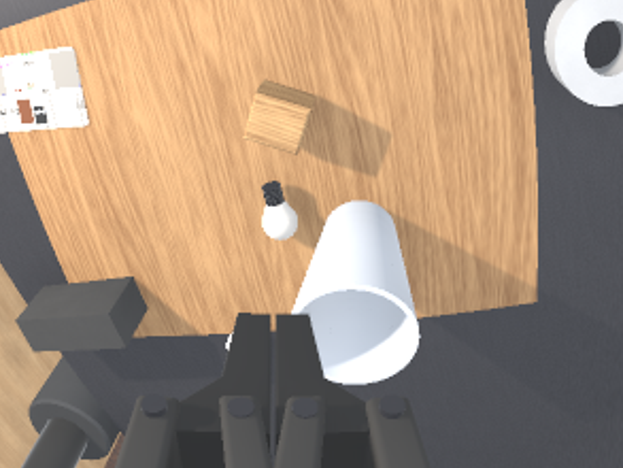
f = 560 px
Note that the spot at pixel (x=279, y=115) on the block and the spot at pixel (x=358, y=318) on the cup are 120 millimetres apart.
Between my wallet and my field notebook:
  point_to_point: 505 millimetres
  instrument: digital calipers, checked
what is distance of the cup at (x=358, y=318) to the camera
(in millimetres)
About 312 millimetres.
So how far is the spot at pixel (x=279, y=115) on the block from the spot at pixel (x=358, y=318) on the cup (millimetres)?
120 millimetres.
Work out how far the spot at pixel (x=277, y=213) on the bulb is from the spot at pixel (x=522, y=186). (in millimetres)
About 148 millimetres.
